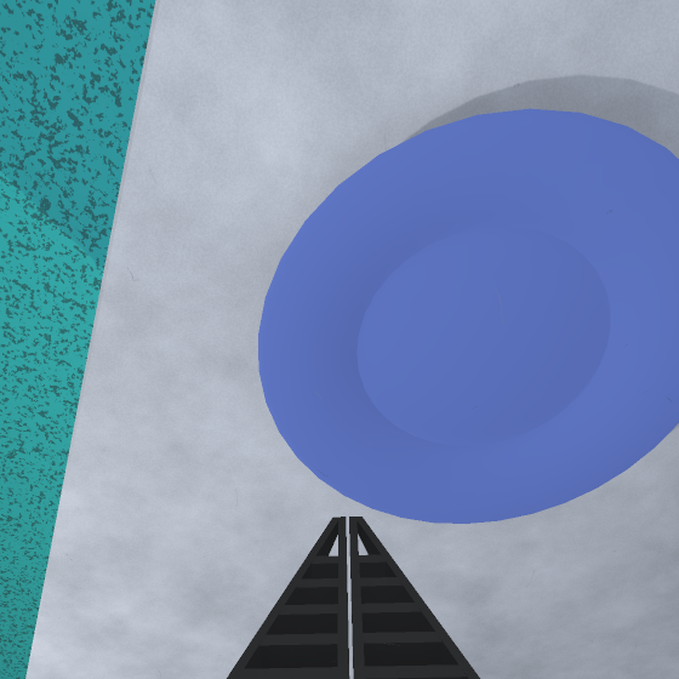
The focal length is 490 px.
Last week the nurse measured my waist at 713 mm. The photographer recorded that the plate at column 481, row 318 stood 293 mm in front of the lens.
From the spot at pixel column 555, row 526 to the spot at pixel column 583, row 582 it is 83 mm.
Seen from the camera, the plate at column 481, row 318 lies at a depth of 293 mm.
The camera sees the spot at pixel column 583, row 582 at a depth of 428 mm.
